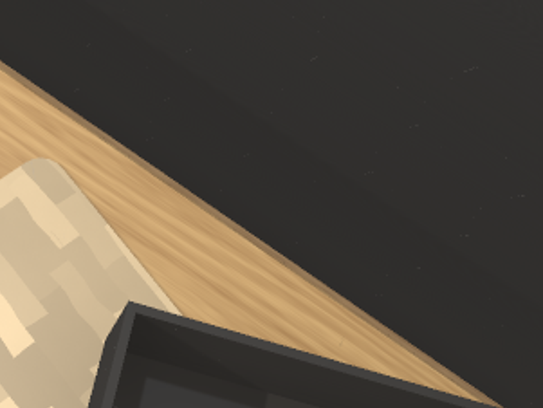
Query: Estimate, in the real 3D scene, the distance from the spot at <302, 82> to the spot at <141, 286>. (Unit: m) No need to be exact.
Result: About 0.49m
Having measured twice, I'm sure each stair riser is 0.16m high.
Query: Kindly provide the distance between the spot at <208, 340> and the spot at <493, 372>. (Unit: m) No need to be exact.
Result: About 0.83m
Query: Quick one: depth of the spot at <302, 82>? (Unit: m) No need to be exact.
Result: About 0.89m
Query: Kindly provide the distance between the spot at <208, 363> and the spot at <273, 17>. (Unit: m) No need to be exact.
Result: About 0.49m
